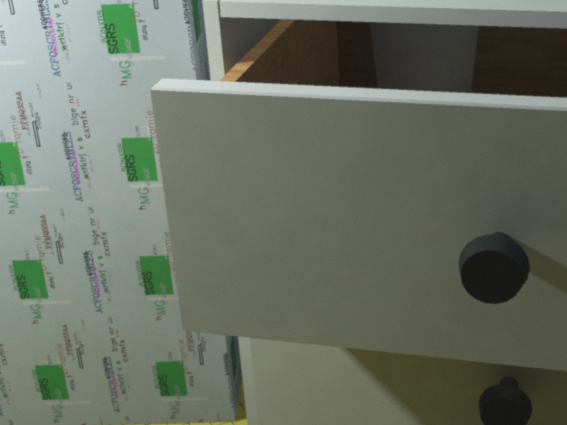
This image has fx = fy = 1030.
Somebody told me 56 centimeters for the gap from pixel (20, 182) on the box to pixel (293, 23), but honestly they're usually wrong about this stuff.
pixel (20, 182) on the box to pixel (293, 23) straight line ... 17.4 centimeters
